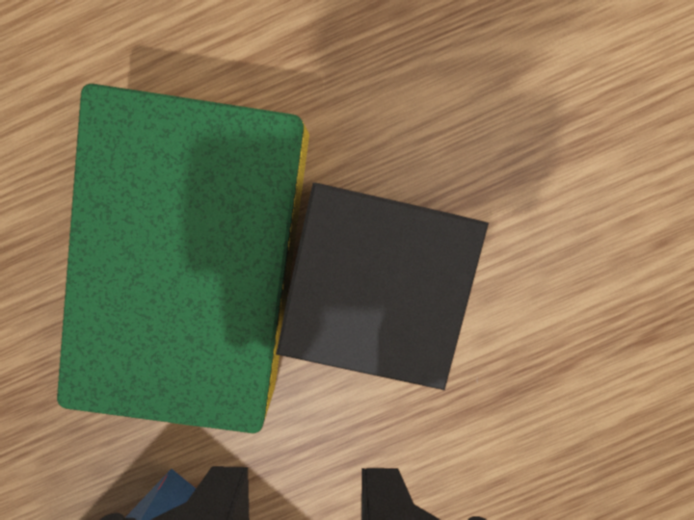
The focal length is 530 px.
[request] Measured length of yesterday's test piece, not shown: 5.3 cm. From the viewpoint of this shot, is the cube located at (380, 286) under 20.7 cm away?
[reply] Yes.
